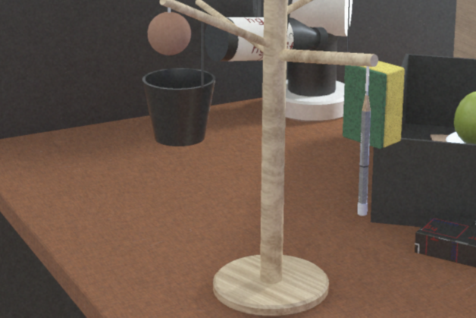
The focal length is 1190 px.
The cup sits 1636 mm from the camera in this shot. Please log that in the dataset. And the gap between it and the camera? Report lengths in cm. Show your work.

Distance from the camera ~ 163.6 cm (your figure)
There's nothing to calculate: the depth is 163.6 cm.
